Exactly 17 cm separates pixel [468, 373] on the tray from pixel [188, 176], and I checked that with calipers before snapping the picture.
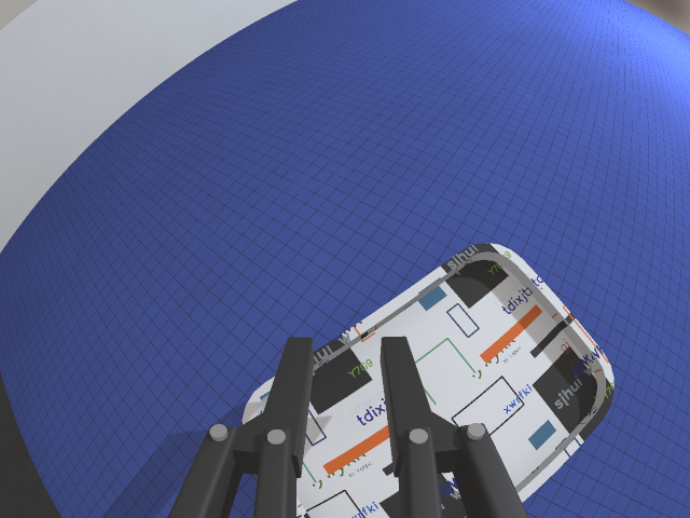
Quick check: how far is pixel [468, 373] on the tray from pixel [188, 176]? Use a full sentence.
Measured in 3D, the distance from pixel [468, 373] on the tray to pixel [188, 176] is 17 cm.
